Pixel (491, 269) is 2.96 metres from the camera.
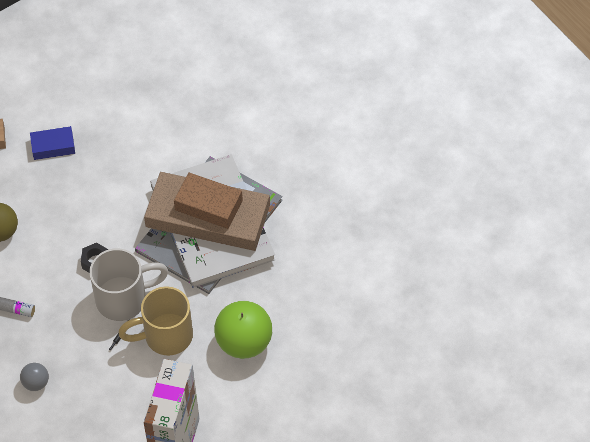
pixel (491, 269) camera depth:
2.96 metres
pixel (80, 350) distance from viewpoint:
2.9 metres
